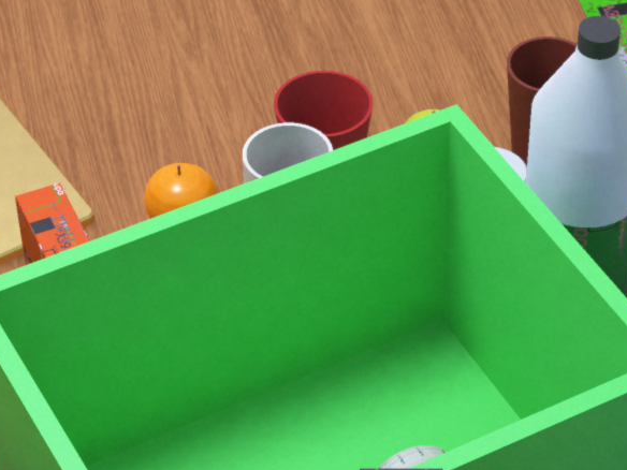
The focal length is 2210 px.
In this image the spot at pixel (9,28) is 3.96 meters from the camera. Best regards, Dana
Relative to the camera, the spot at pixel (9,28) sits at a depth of 3.96 meters.
